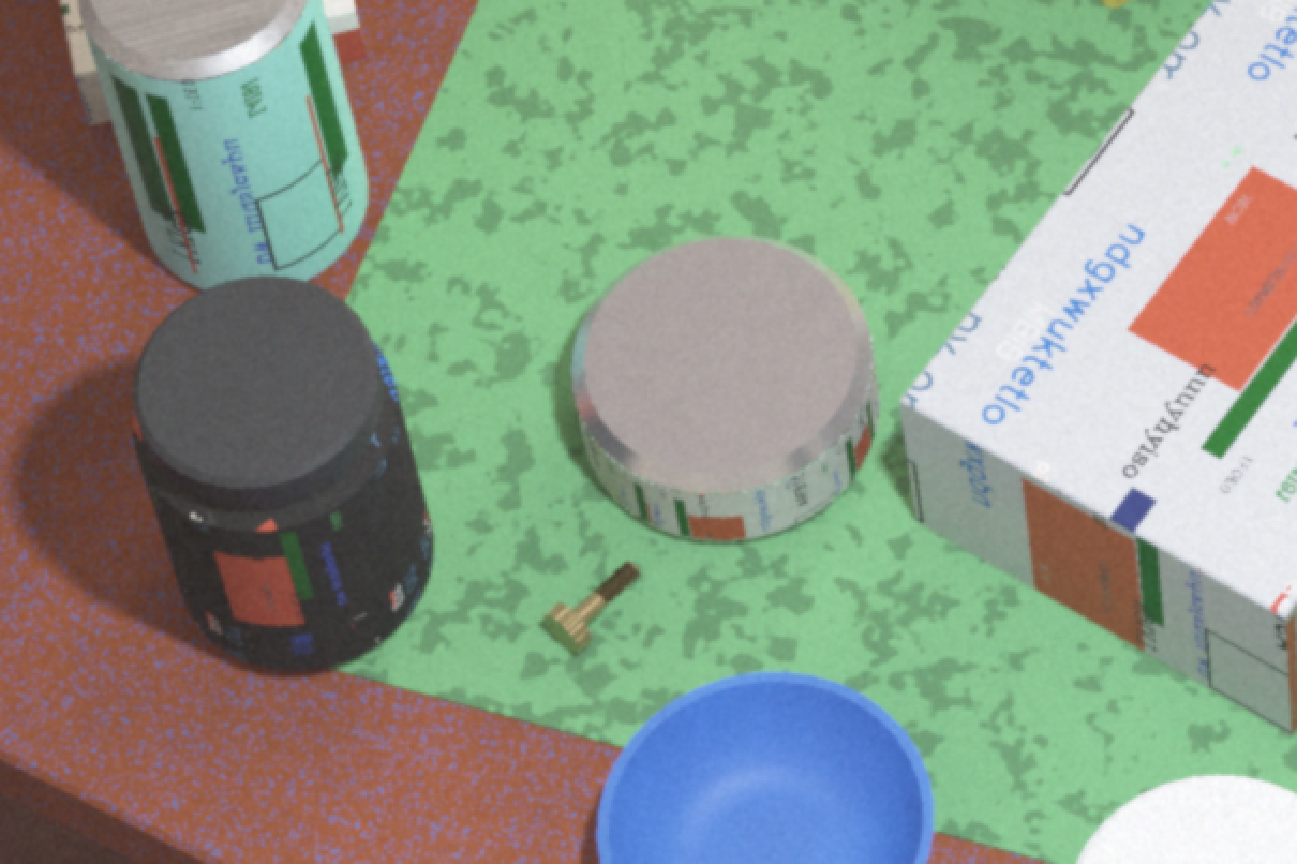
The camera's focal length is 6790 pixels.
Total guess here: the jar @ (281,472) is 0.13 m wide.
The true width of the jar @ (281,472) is 0.07 m.
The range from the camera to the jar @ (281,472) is 1.81 m.
